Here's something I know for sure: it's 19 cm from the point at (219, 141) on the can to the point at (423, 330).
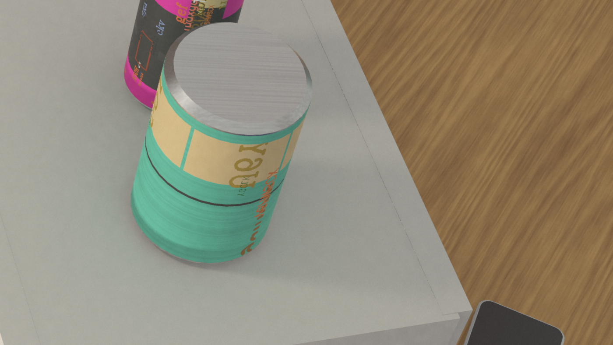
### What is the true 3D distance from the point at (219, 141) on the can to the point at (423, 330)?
19 cm

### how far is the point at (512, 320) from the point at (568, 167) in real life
Roughly 20.6 cm

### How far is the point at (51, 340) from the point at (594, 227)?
Roughly 80.3 cm

